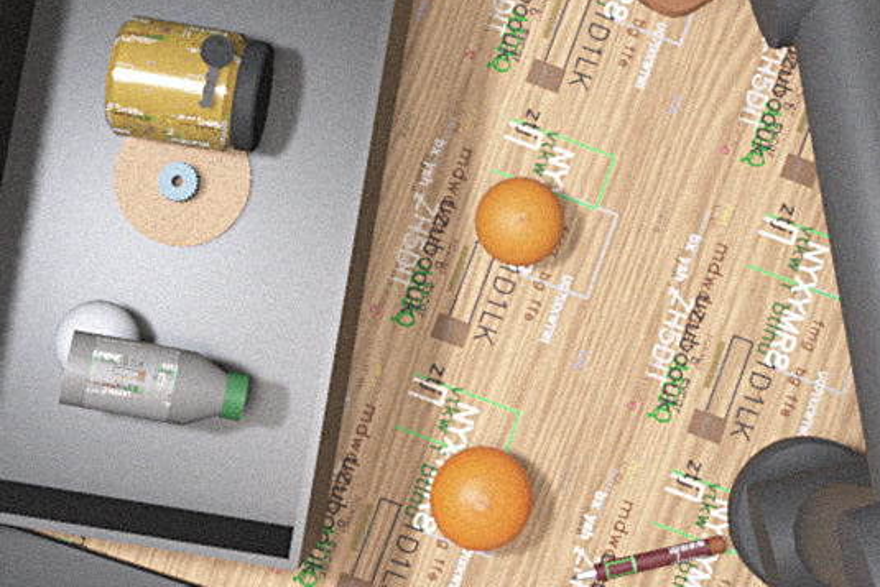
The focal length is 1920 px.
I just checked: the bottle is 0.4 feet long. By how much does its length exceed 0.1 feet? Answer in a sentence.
That would be 0.3 feet.
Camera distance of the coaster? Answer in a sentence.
The camera is 4.6 feet from the coaster.
